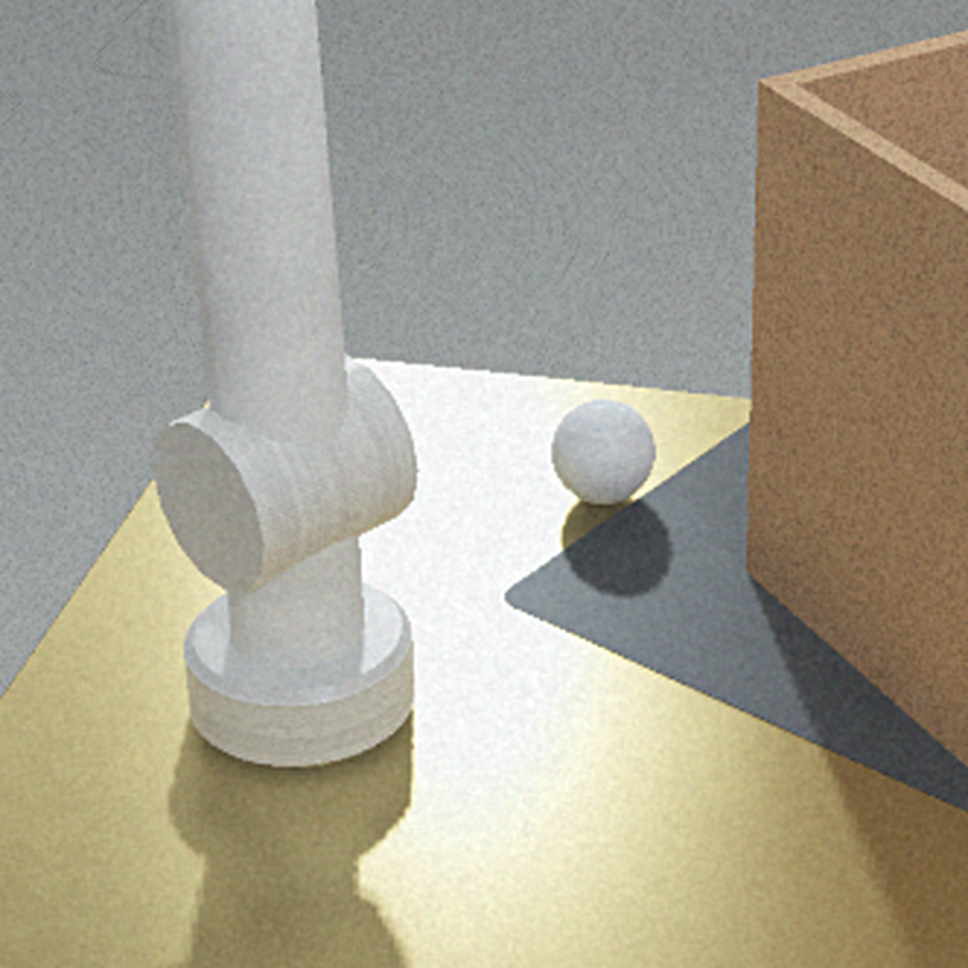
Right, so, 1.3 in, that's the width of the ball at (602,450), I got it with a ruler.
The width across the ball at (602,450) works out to 1.3 in.
